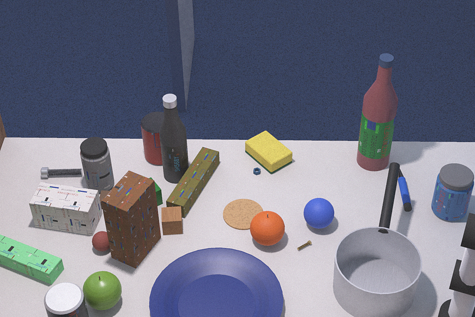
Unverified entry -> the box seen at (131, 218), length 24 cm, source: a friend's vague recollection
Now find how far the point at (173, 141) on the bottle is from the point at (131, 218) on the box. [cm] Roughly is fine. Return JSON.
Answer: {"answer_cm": 25}
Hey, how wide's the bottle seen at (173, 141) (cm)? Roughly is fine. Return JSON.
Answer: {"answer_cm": 6}
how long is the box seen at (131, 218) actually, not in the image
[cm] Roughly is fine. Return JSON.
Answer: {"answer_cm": 20}
